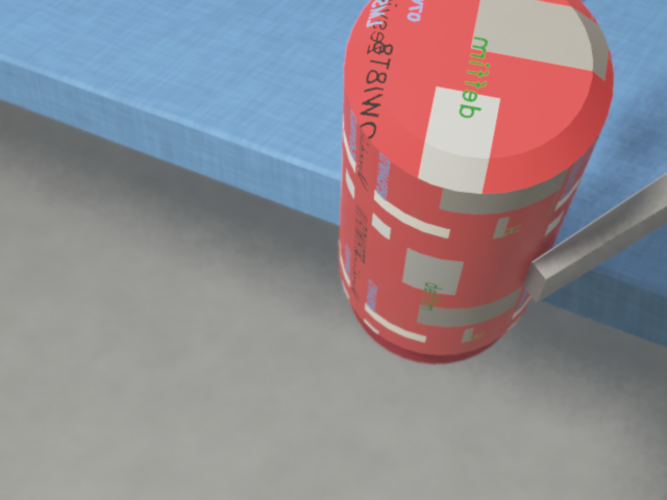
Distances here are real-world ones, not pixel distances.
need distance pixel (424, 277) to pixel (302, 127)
About 0.268 metres apart.

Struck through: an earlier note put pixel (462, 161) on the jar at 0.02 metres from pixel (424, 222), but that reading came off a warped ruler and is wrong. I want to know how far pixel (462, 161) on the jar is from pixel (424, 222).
Close to 0.028 metres.

